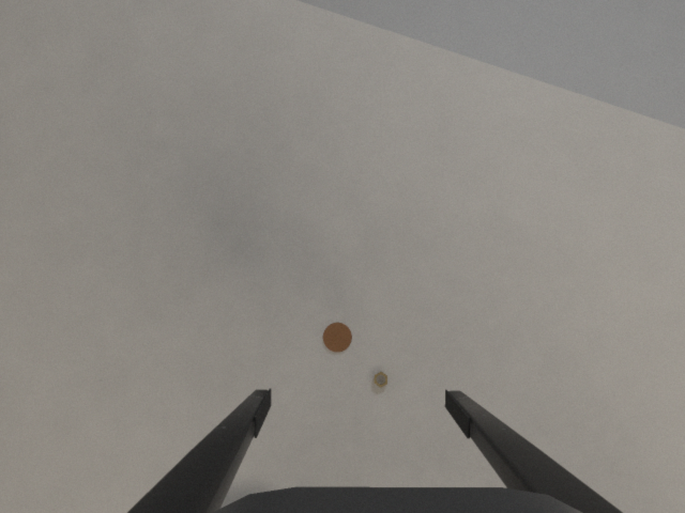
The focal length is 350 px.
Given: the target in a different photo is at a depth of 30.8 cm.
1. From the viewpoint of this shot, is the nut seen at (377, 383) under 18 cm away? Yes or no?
No
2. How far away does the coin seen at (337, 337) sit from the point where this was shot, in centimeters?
27
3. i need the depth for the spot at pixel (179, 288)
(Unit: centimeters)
29.8
